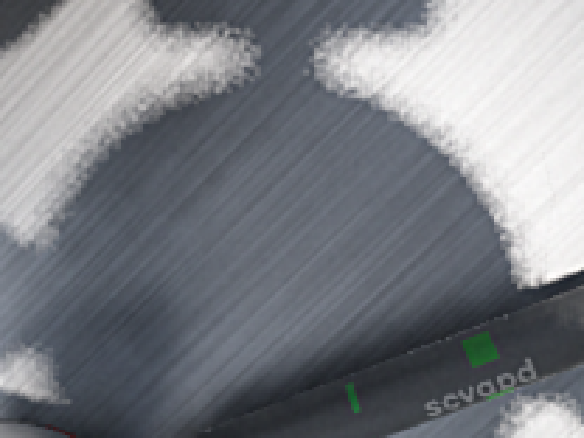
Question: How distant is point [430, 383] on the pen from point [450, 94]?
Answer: 1.7 inches

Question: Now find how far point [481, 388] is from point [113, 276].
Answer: 2.4 inches

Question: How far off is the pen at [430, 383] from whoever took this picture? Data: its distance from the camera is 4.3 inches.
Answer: 4.3 inches

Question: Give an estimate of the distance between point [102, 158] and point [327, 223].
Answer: 1.6 inches

